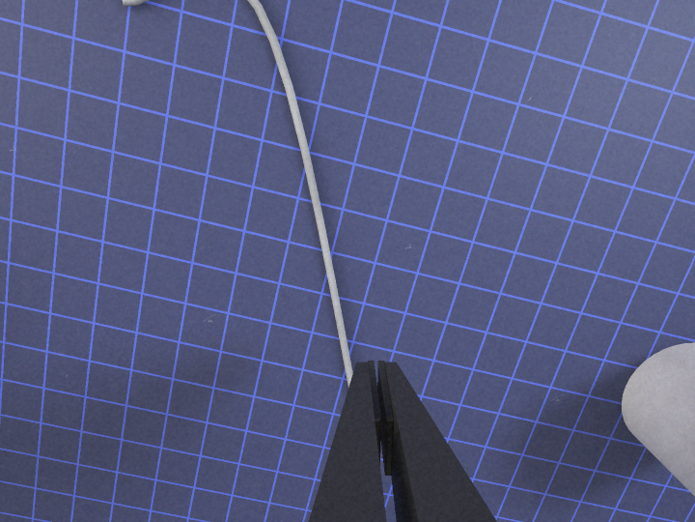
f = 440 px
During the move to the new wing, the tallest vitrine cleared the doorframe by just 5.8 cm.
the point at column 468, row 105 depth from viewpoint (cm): 16.3
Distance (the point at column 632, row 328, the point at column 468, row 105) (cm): 11.8
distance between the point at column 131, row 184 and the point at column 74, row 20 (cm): 5.9
